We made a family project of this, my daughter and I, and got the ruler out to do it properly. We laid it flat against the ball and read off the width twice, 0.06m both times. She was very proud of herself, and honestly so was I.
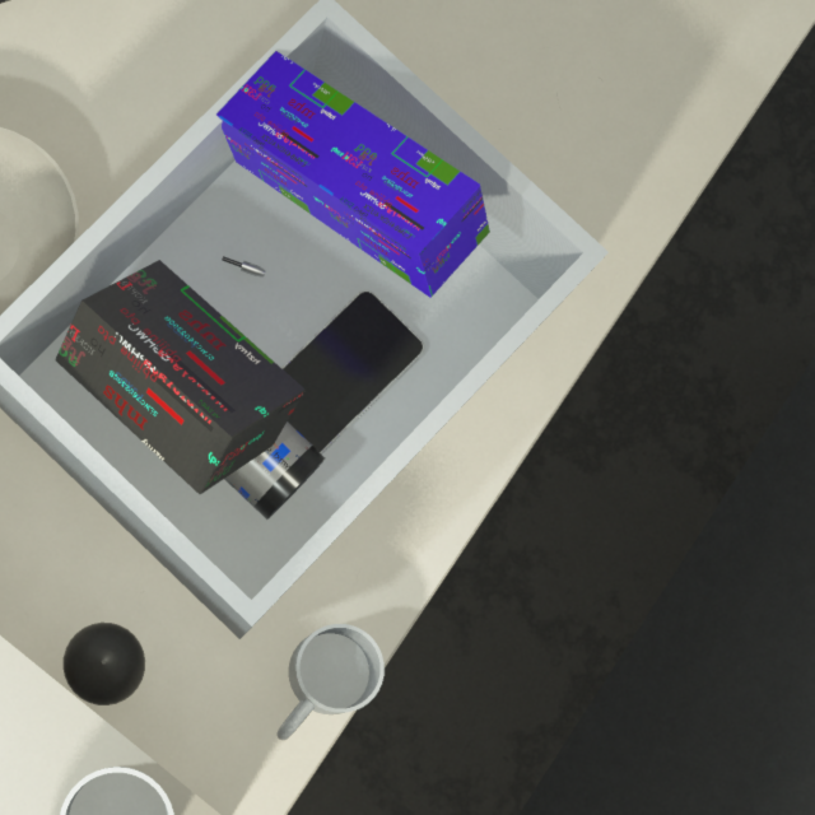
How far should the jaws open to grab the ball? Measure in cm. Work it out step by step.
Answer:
Physical size ≈ 6.0 cm (your figure)
Answer: 6.0 cm
